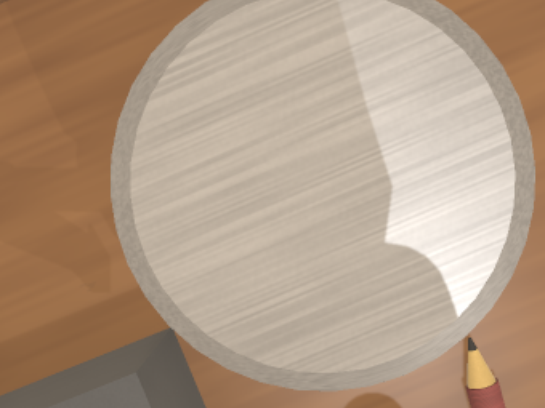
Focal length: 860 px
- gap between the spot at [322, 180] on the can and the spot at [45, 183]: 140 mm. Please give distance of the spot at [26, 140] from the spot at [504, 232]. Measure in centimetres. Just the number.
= 16
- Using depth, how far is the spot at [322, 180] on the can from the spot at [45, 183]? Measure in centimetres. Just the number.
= 14
